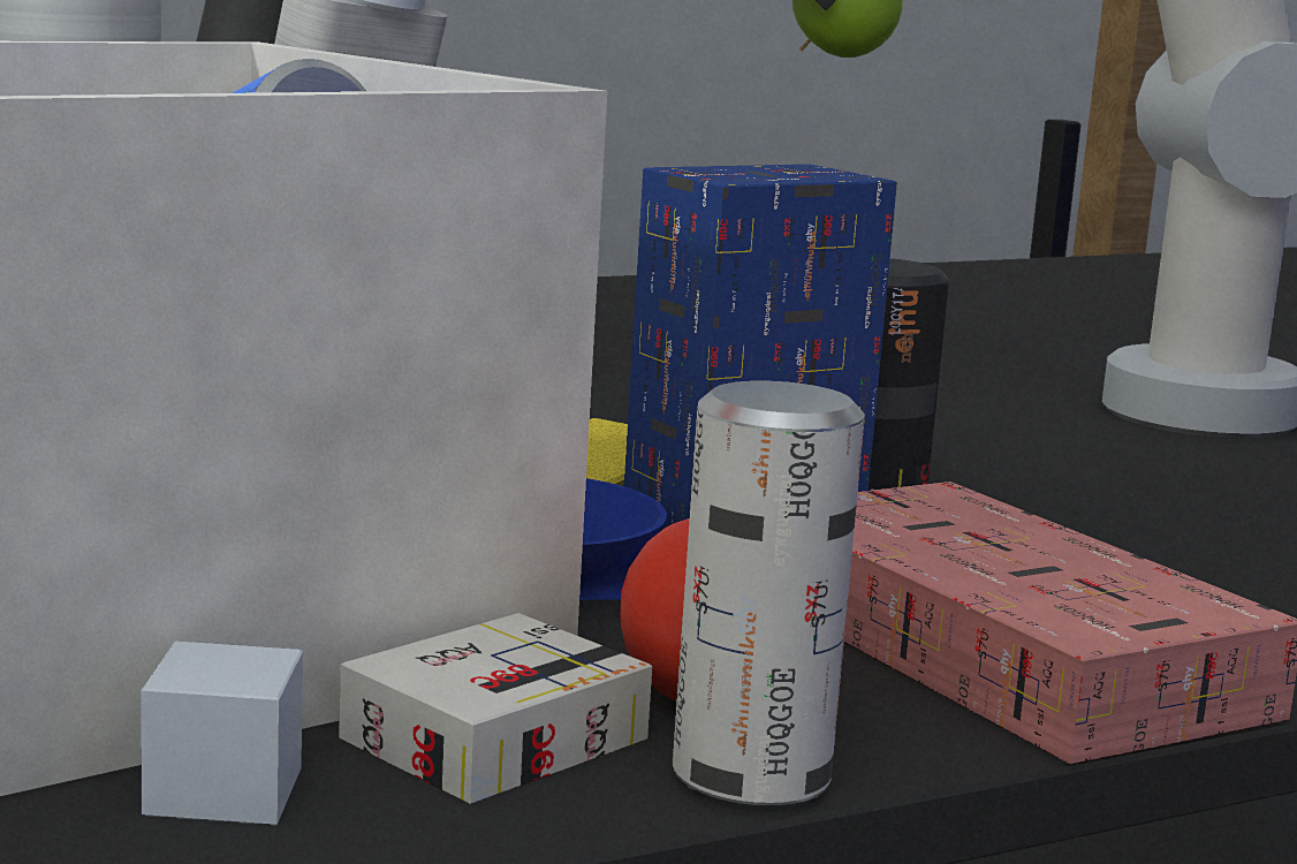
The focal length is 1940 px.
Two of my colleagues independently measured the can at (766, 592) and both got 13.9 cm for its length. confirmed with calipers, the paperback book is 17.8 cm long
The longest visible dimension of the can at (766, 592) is 13.9 cm.
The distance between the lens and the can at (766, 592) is 61.1 cm.
